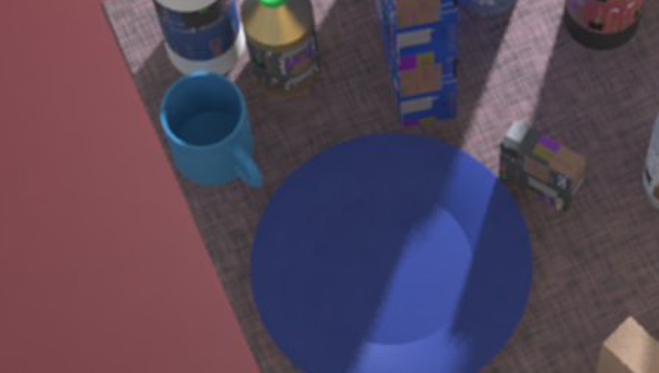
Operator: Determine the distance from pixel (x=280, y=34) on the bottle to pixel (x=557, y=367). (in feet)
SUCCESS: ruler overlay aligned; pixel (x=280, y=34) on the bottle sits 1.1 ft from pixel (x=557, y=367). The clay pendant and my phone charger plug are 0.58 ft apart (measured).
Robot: According to the information above, 1.1 ft.
